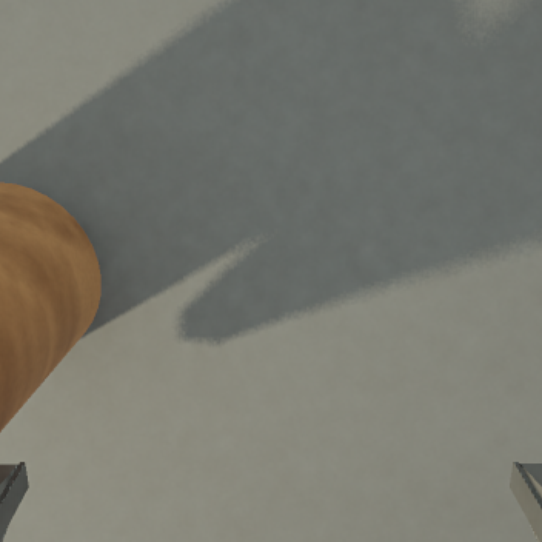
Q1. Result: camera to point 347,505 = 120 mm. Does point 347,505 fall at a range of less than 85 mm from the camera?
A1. no

